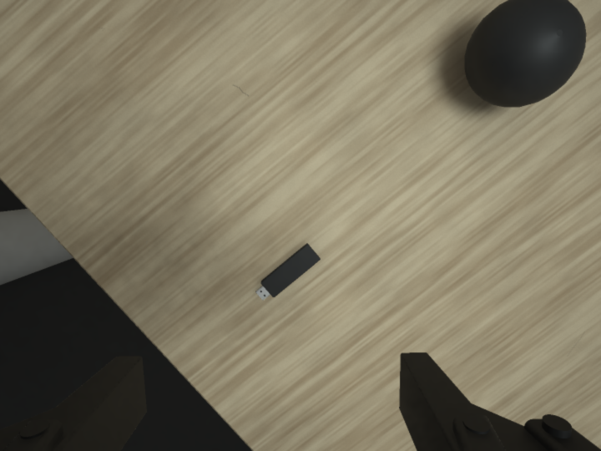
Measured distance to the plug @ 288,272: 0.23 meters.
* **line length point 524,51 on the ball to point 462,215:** 0.101 meters
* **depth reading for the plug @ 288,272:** 0.23 meters
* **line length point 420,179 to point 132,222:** 0.19 meters
